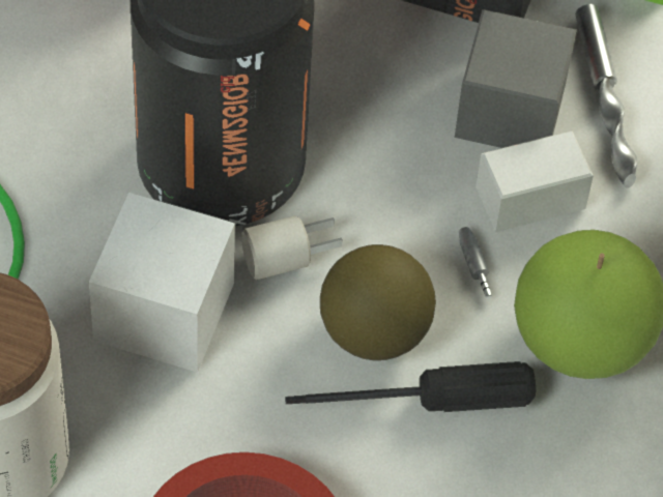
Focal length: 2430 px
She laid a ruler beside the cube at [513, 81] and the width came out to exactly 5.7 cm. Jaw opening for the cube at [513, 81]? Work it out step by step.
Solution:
Real size = 5.7 cm (given)
Answer: 5.7 cm
